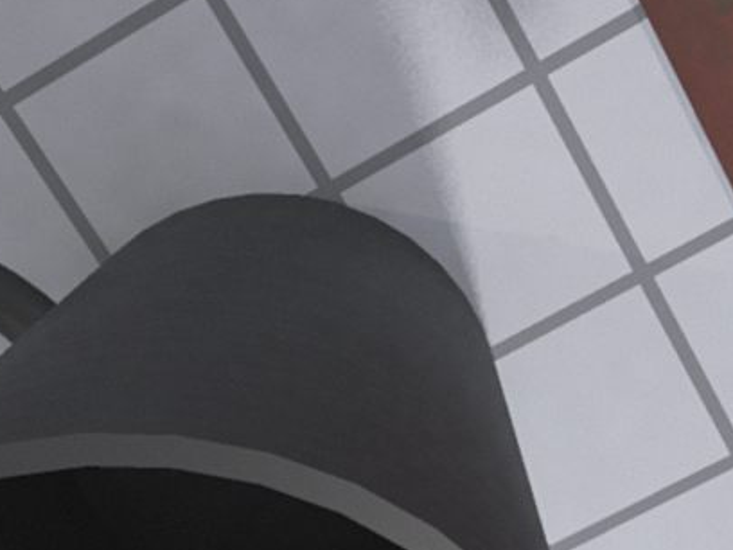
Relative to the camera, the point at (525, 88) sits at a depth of 18.2 cm.
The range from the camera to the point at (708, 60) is 106 cm.
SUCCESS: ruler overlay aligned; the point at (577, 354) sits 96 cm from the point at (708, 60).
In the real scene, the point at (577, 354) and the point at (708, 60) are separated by 96 cm, point to point.
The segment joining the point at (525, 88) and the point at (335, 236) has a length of 4.9 cm.
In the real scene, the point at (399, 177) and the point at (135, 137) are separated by 5.1 cm, point to point.
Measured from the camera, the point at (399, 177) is 18.7 cm away.
